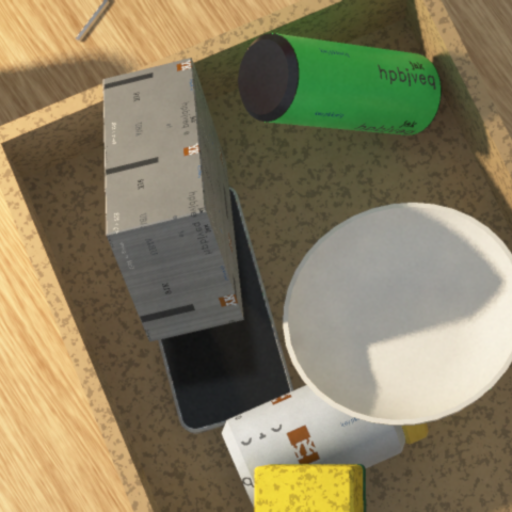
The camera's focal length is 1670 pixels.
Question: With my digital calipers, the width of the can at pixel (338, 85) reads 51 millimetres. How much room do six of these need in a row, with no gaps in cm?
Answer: That comes to 30.6 centimeters.

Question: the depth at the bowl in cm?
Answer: Measured from the camera, the bowl is 102.5 centimeters away.

